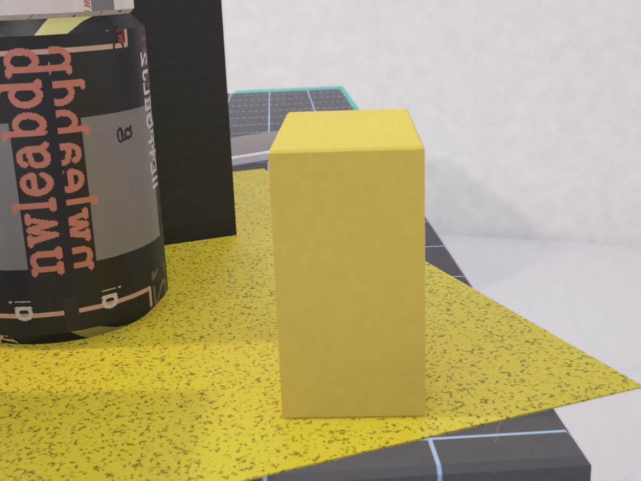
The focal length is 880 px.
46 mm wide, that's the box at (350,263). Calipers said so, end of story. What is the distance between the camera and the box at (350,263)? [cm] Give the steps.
True size = 4.6 cm (given)
Edges: (274, 265), (425, 262)
Size in pixels = sqrt((425 - 274)^2 + (265 - 262)^2) = 151 px
Distance from the camera = focal length * true size / size in pixels = 880 * 4.6 / 151 = 26.8 cm
